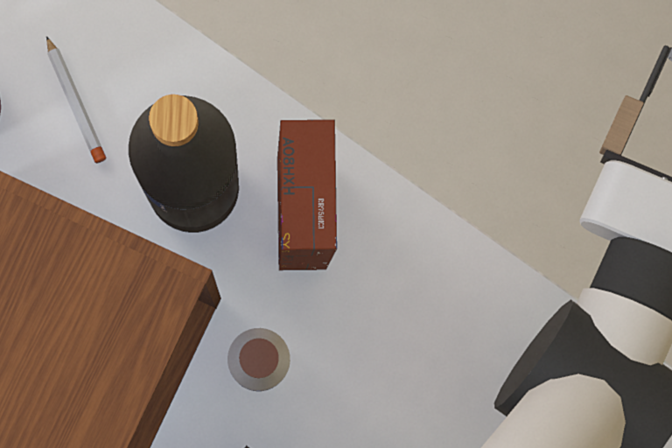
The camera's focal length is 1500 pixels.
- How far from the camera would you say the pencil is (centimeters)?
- 123.5 centimeters
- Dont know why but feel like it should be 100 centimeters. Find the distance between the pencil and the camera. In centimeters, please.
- 123.5 centimeters
